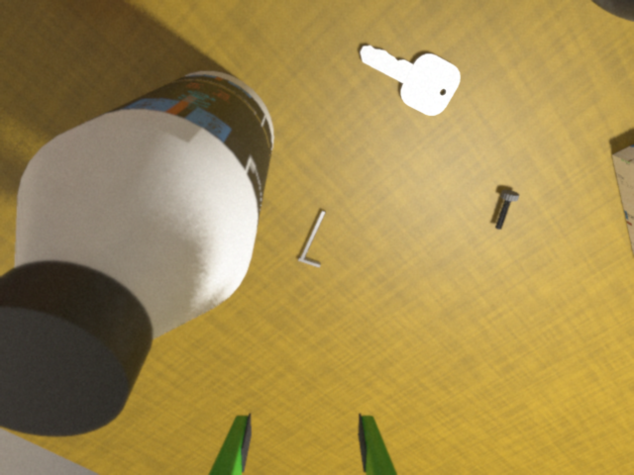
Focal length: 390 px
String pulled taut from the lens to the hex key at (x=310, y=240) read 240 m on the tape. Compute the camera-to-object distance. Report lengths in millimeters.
It looks closer to 237 millimetres, so I'd double-check that 240 m.
